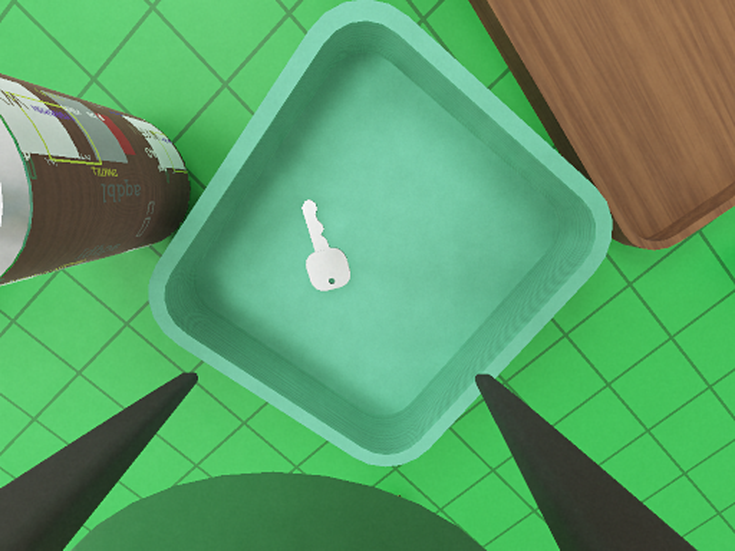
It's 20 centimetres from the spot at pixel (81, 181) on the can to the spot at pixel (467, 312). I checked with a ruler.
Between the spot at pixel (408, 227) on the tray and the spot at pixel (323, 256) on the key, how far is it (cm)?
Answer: 5.3cm
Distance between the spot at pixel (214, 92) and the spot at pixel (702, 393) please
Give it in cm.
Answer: 36.8cm
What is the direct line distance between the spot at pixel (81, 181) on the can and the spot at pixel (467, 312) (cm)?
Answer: 20cm
